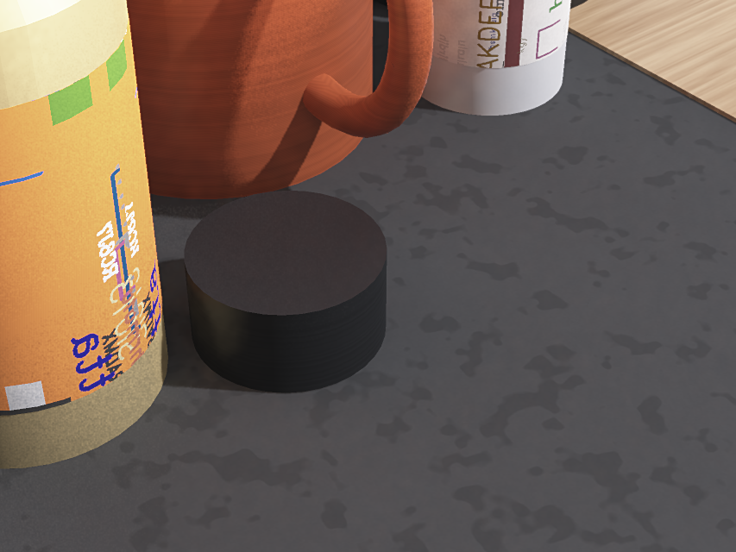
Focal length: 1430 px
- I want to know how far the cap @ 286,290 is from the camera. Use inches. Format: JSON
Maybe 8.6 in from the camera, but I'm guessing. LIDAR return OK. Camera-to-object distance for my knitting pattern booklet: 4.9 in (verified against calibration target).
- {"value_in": 11.7}
